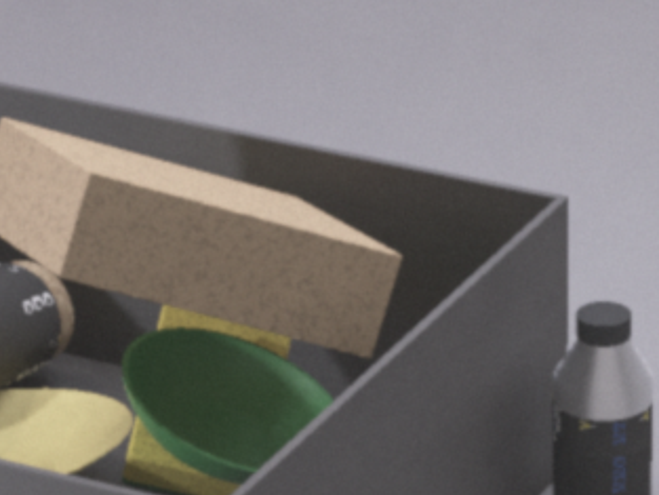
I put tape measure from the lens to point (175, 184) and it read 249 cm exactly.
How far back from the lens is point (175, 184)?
249 cm.
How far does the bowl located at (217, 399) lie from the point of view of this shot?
257 cm.
